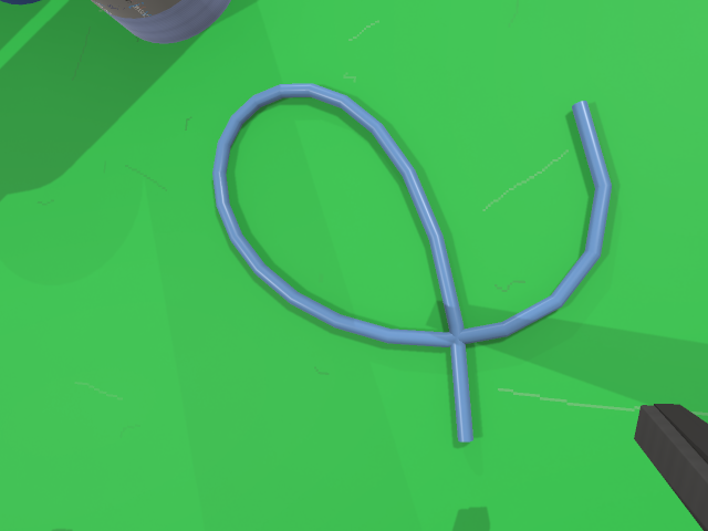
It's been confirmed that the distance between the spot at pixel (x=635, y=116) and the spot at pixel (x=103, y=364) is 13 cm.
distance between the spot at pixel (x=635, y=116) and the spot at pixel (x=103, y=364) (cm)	13
